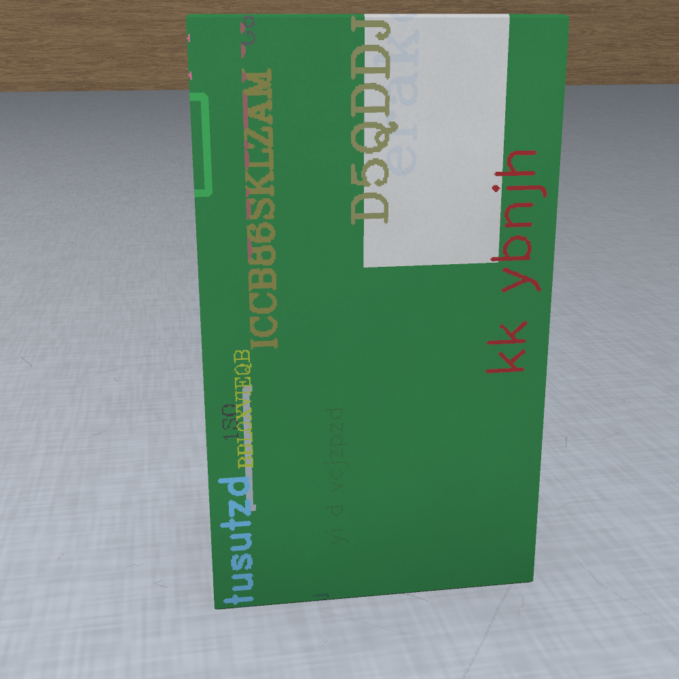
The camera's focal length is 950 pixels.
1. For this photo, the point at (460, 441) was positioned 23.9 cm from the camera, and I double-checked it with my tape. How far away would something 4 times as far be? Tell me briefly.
That would be 95.6 cm.
